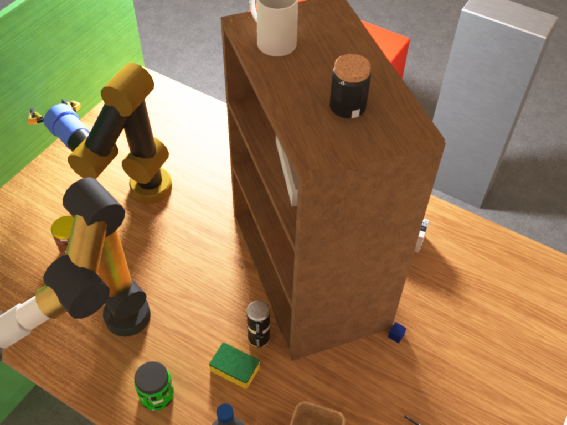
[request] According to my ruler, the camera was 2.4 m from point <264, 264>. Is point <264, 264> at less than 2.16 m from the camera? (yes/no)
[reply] no
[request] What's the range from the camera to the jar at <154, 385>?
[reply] 1.99 m
